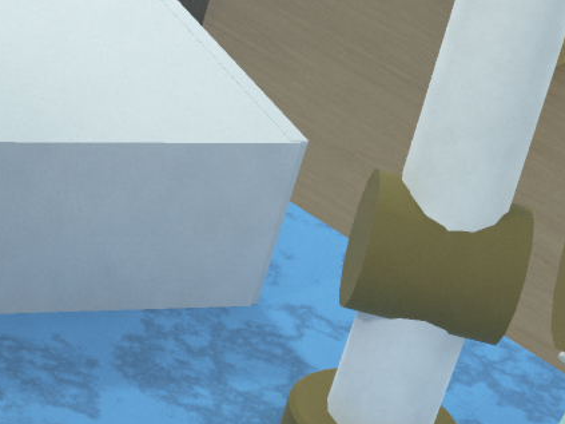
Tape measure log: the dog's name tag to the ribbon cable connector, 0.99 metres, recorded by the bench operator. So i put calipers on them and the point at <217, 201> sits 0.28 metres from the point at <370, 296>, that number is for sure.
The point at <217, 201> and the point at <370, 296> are 0.28 metres apart.
